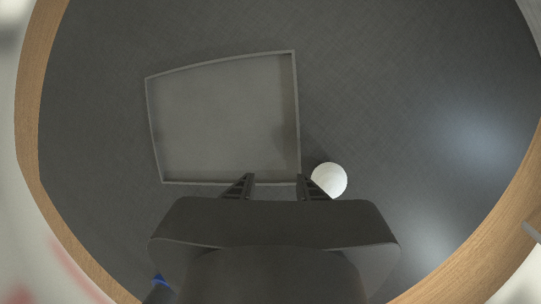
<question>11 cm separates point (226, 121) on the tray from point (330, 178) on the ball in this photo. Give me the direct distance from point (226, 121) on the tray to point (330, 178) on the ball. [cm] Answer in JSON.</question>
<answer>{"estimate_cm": 11}</answer>
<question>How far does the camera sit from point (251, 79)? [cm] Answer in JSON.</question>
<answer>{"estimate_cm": 17.3}</answer>
